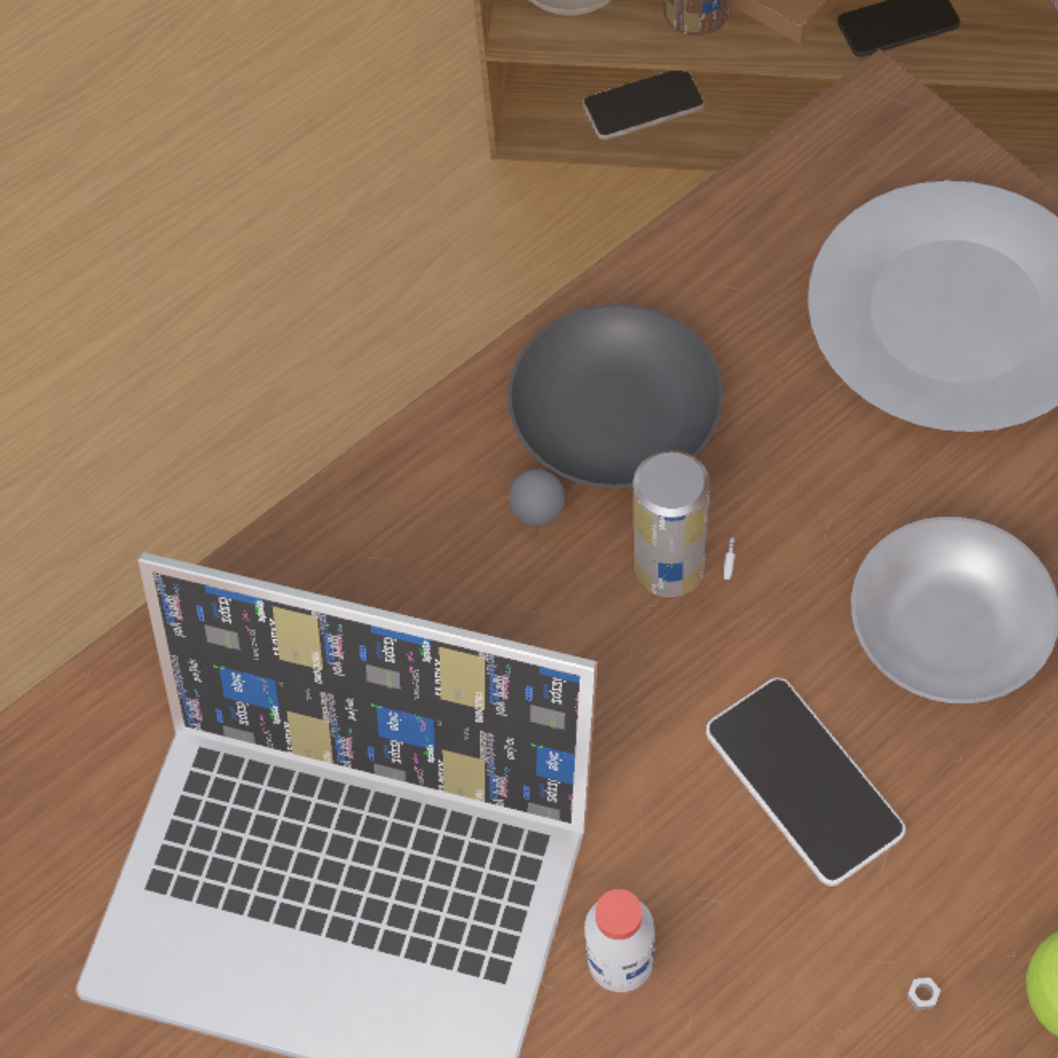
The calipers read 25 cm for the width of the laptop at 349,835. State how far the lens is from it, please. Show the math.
Actual size ≈ 25.0 cm (given)
Edge pixels: (152, 792), (567, 892)
Size in pixels = sqrt((567 - 152)^2 + (892 - 792)^2) = 427 px
Focal length ≈ 1940 px
Distance = focal length * actual size / size in pixels = 1940 * 25.0 / 427 = 113.6 cm
